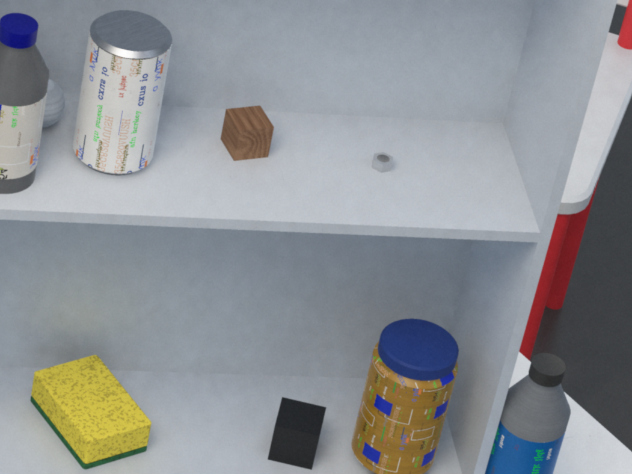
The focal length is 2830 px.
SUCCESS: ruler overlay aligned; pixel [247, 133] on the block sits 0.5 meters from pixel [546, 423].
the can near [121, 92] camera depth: 3 meters
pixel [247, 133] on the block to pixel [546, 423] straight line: 0.5 meters
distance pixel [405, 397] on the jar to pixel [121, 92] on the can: 0.5 meters
